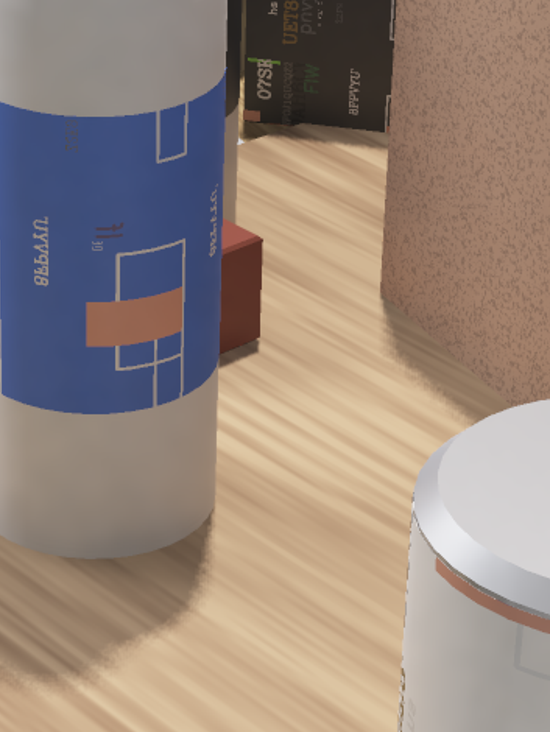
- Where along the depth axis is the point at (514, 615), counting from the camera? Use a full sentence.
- The point at (514, 615) has a depth from the camera of 45.2 cm.
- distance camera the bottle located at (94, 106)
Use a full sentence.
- The bottle located at (94, 106) sits 59.4 cm from the camera.
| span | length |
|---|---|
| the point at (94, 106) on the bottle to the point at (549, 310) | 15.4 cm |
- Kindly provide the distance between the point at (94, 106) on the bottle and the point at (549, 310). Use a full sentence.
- Going straight from the point at (94, 106) on the bottle to the point at (549, 310) covers 15.4 cm.
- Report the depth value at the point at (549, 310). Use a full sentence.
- The distance between the lens and the point at (549, 310) is 69.3 cm.
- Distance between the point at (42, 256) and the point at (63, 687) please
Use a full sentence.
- Measured point to point, the point at (42, 256) and the point at (63, 687) are 9.7 cm apart.
